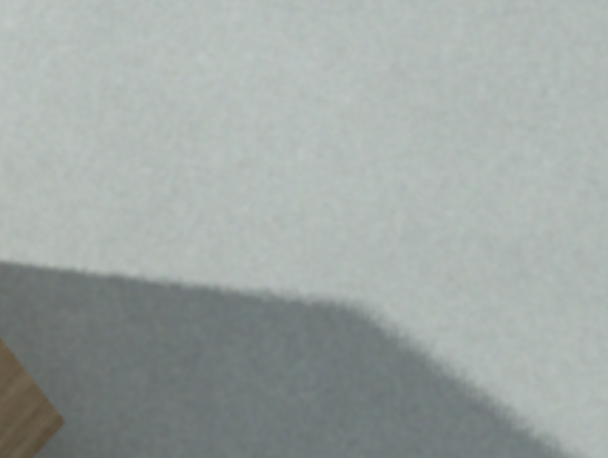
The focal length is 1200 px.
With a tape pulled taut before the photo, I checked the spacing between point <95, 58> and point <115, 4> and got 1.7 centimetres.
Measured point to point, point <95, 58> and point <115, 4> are 1.7 centimetres apart.
